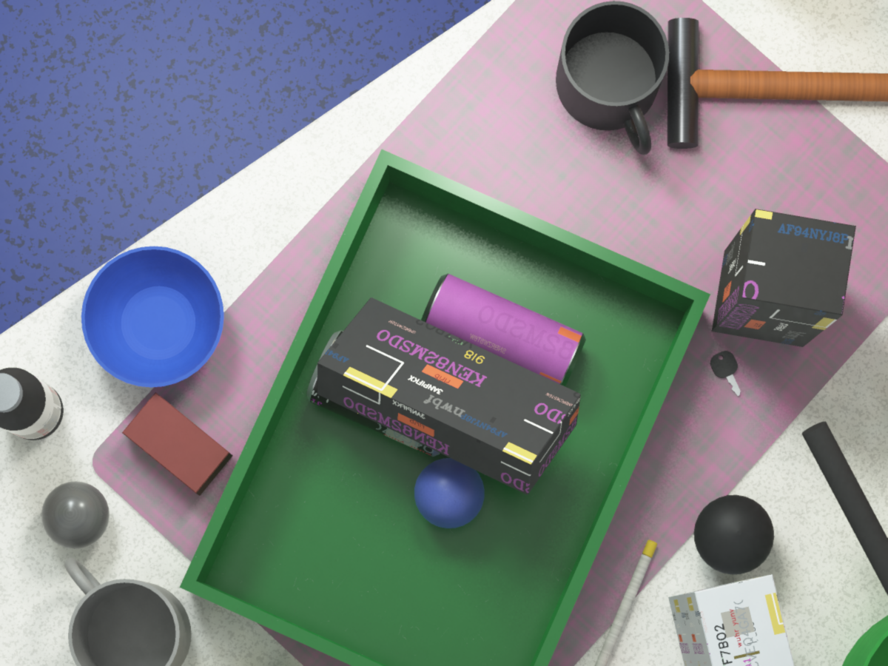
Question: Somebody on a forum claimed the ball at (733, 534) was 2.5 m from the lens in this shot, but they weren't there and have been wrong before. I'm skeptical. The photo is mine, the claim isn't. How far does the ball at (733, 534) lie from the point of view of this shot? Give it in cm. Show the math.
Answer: Actual size: about 6.5 cm
Endpoints: (694, 535), (773, 535)
Apparent size = 773 - 694 = 79 px
Focal length: about 2320 px
Distance = focal length * actual size / apparent size = 2320 * 6.5 / 79 = 190.9 cm
